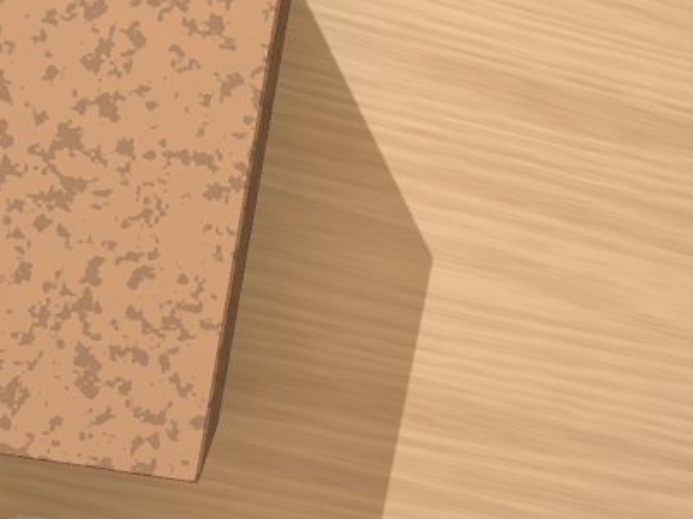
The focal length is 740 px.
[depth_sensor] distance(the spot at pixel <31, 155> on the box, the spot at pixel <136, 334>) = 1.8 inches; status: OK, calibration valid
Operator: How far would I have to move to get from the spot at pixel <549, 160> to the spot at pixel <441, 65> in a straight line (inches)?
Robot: ~1.7 inches
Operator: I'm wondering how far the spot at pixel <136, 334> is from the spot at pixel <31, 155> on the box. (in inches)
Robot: 1.8 inches
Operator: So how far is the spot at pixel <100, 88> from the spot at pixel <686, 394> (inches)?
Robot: ~7.5 inches
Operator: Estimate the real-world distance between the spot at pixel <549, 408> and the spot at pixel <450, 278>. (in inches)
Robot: ~2 inches
